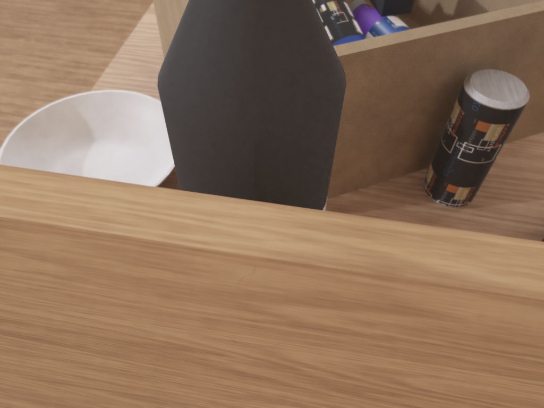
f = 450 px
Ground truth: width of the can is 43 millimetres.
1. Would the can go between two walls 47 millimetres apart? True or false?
true
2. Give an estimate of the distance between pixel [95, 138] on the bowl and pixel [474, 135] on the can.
The direct distance between pixel [95, 138] on the bowl and pixel [474, 135] on the can works out to 330 millimetres.
